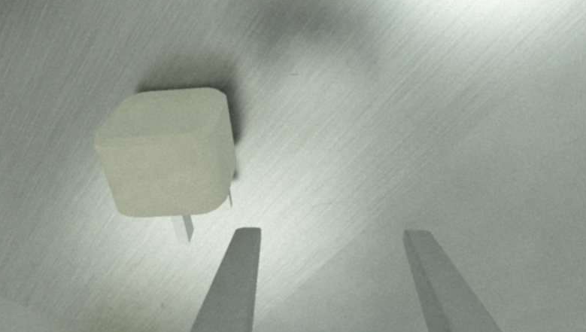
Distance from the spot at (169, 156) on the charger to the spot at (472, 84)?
approximately 105 millimeters
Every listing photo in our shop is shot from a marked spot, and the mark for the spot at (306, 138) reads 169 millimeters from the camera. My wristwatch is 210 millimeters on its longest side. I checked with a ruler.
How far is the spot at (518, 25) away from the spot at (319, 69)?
approximately 66 millimeters
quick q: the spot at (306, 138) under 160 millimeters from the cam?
no
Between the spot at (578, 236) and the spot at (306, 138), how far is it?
approximately 126 millimeters
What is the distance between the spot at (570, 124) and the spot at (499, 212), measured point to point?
approximately 44 millimeters
